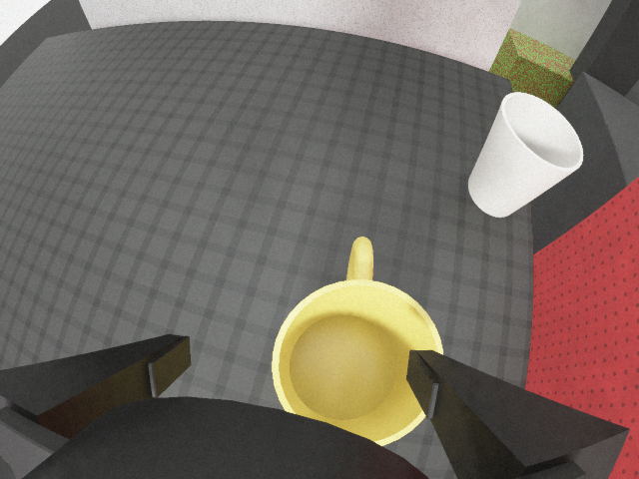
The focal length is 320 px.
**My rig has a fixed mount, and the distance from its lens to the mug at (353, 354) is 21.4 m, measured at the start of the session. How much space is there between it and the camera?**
I think there's been a mix-up: it looks like 21.4 cm, not 21.4 m.

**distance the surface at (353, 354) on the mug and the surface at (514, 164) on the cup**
Roughly 17.8 cm.

